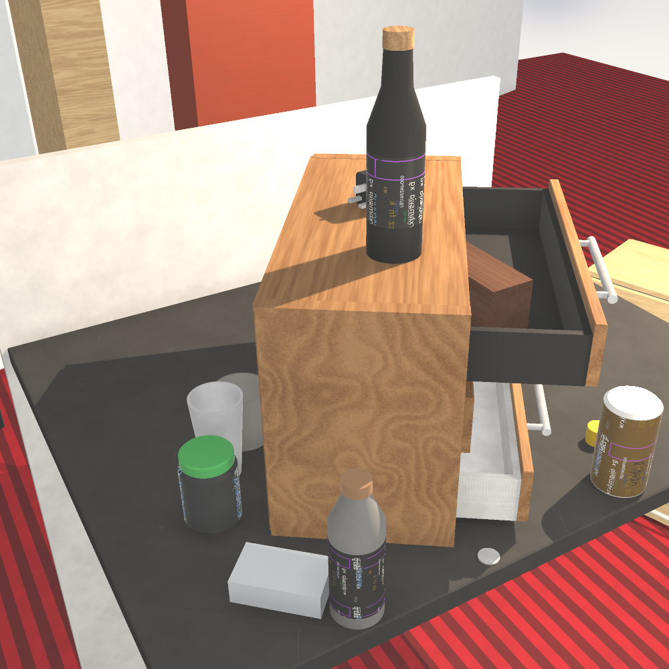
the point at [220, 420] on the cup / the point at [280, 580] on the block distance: 20.7 cm.
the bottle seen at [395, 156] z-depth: 83.2 cm.
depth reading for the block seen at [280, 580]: 86.8 cm.
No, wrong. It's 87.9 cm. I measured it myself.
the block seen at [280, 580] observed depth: 87.9 cm.
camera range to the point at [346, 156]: 120.2 cm.
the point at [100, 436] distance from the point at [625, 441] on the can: 67.3 cm.
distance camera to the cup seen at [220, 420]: 99.8 cm.
